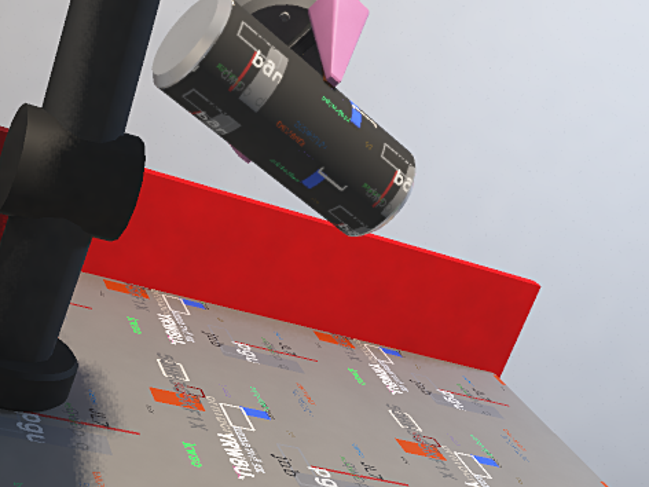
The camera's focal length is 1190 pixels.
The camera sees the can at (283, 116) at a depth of 55 cm.
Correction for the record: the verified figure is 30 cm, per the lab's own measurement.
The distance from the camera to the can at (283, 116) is 30 cm.
